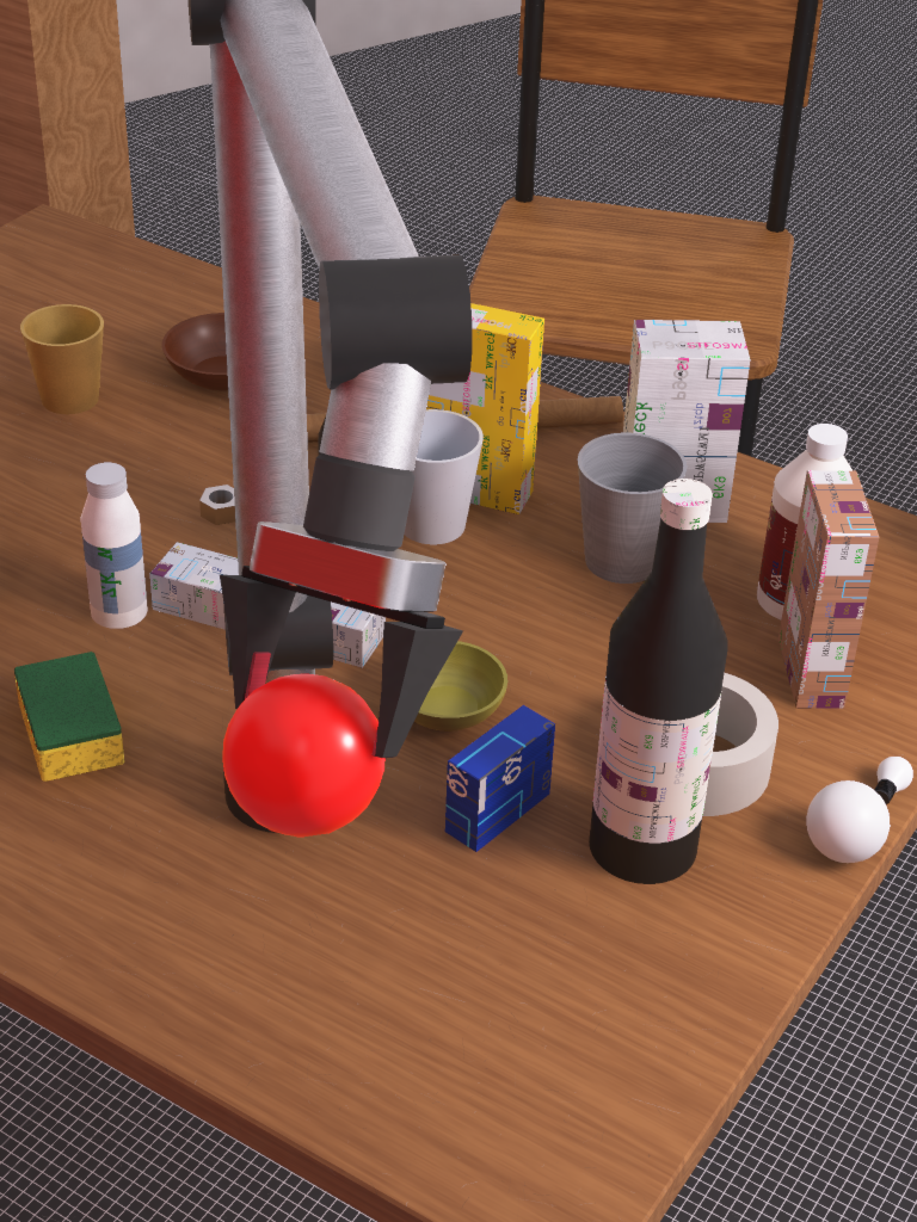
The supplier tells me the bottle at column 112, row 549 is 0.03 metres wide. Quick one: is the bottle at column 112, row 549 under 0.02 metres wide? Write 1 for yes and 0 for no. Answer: 0
